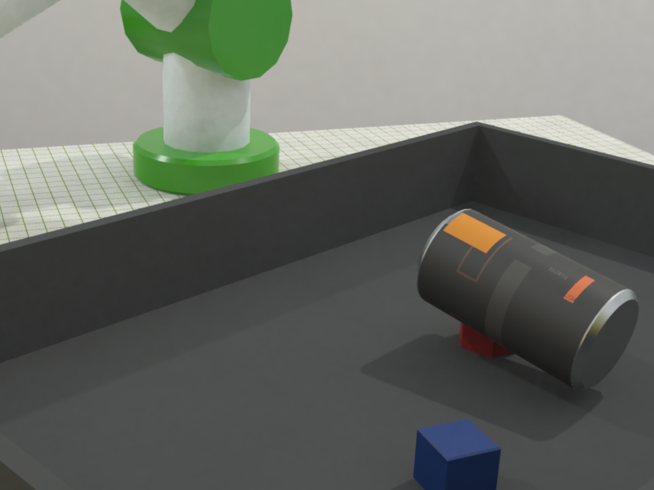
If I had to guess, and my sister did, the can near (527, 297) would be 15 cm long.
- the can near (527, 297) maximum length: 13.3 cm
